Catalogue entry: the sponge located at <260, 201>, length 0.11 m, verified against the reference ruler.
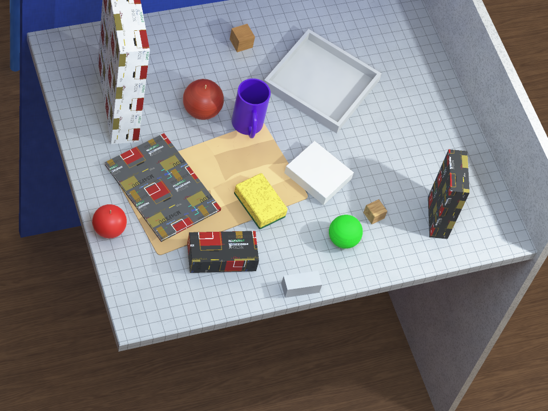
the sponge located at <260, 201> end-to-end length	0.11 m
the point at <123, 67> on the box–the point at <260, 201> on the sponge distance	0.42 m
